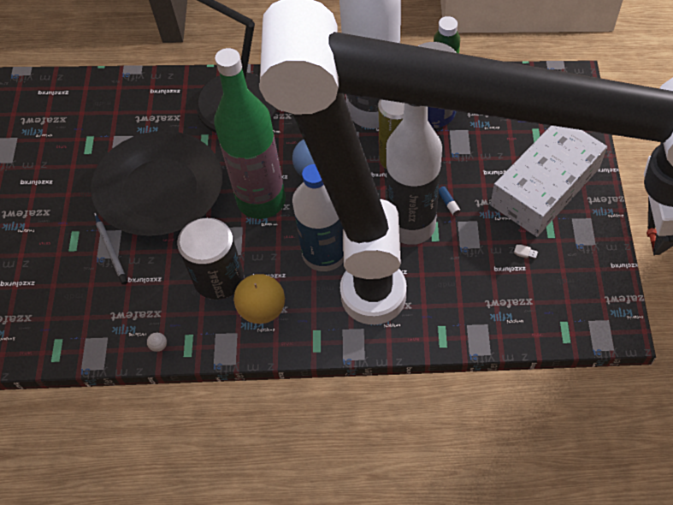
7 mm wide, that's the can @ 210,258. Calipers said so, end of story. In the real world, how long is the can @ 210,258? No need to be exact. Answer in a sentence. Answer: I'd put the can @ 210,258 at 12cm.
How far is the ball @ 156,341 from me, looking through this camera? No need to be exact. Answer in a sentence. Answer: I'd estimate 116cm.
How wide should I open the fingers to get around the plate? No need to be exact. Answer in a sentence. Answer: It's about 20cm across.
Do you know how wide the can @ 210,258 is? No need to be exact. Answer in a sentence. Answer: It looks closer to 7cm, so I'd double-check that 7 mm.
